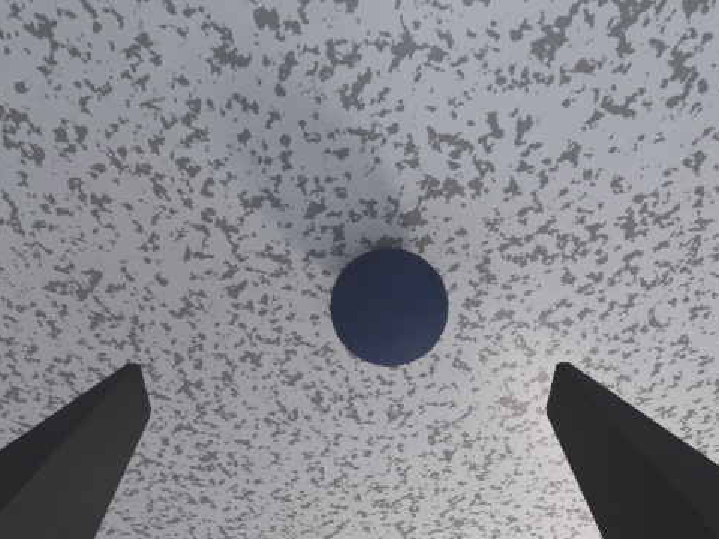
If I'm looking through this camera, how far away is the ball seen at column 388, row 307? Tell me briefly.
The ball seen at column 388, row 307 sits about 21.8 centimeters away.

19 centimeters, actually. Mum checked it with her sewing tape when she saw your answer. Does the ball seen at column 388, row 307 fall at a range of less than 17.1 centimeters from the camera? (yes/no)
no

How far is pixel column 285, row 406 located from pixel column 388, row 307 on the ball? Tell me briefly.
I get 14.7 centimeters.

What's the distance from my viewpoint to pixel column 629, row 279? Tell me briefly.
24.3 centimeters.

